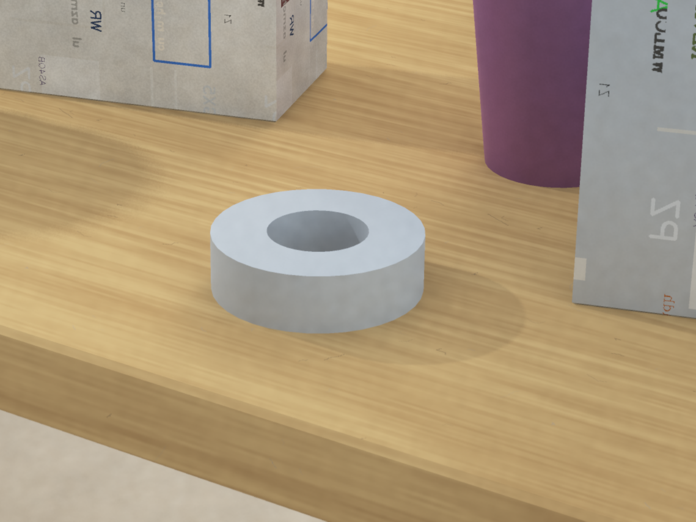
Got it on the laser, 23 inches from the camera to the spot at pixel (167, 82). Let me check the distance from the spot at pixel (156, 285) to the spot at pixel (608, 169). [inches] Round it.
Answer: 4
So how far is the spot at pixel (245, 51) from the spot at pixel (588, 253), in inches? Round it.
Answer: 6
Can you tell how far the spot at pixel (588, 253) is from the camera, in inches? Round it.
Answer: 18
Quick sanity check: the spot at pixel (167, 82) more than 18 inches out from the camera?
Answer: Yes
